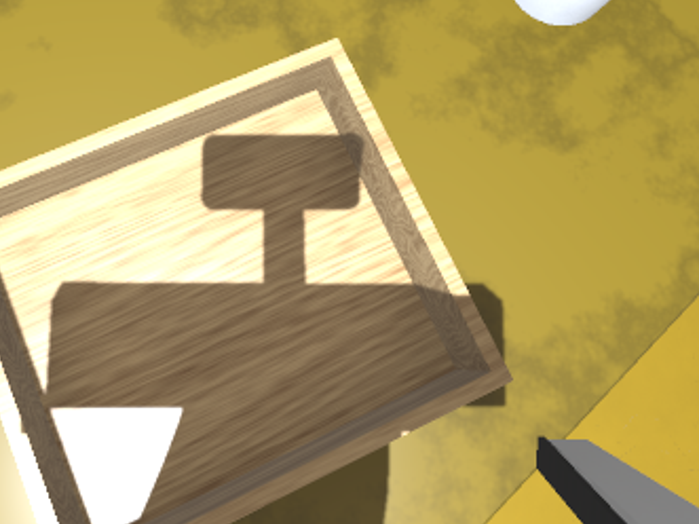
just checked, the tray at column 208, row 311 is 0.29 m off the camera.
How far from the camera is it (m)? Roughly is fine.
0.29 m

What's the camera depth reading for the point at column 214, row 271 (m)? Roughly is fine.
0.29 m

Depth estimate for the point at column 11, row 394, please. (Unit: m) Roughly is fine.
0.24 m

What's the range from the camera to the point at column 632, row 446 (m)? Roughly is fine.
0.96 m

